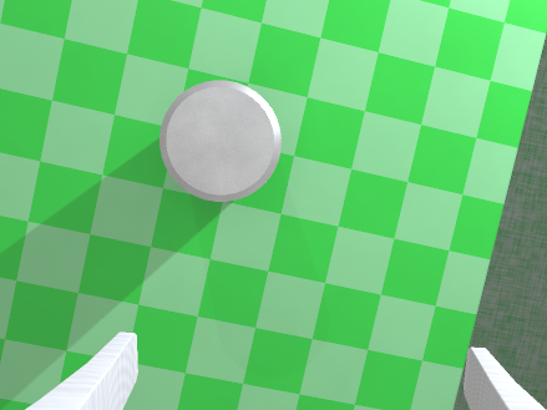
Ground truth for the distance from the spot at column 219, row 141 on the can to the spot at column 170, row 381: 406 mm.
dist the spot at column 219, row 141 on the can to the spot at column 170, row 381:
406 mm
